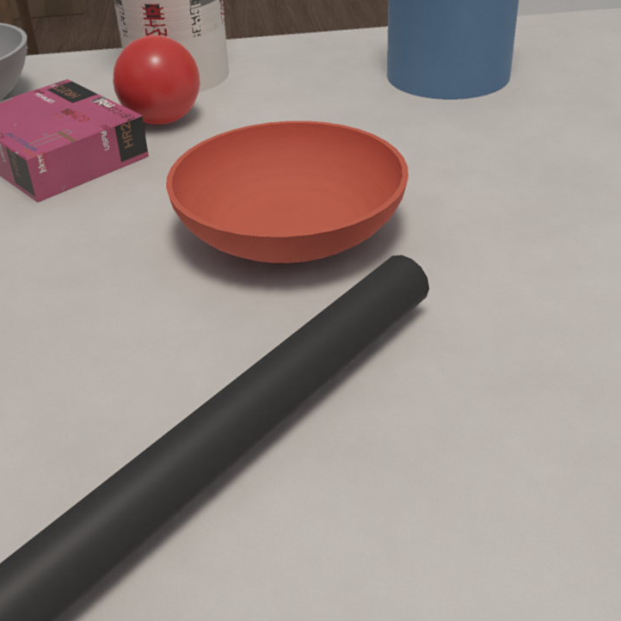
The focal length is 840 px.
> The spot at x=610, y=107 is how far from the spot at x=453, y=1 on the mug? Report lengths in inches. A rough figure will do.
5 inches.
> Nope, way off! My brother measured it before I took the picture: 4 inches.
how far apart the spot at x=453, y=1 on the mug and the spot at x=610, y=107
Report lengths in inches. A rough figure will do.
4 inches.
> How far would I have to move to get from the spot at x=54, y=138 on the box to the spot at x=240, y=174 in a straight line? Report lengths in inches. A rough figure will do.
4 inches.
